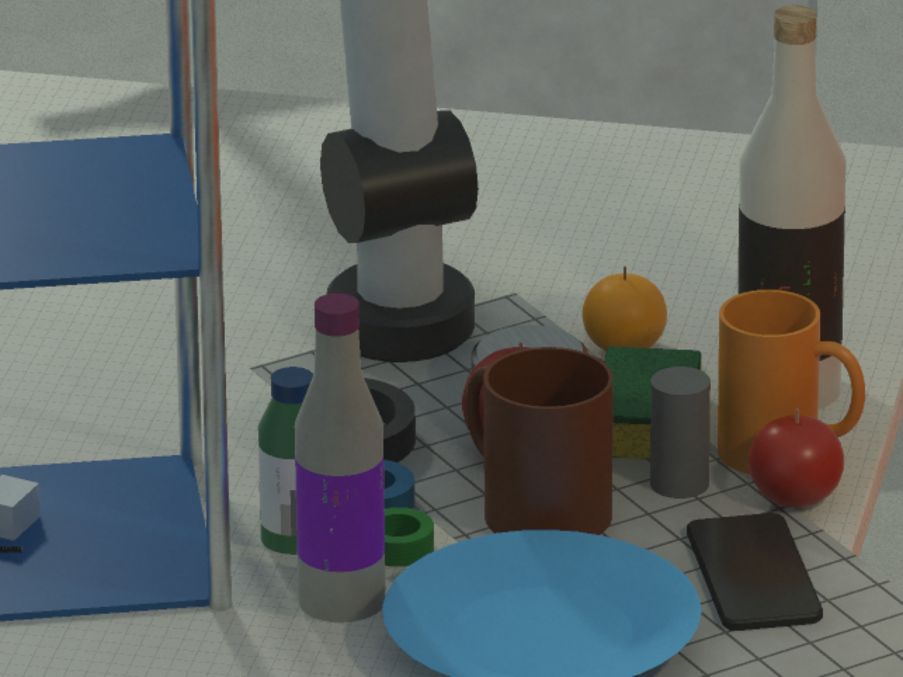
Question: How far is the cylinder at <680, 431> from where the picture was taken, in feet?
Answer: Around 15.9 feet

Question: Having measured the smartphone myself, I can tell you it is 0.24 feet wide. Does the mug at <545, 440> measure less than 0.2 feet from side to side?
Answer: Nope

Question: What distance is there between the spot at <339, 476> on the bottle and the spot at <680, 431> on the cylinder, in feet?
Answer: Around 1 foot

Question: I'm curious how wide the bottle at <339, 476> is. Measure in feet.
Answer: Around 0.2 feet

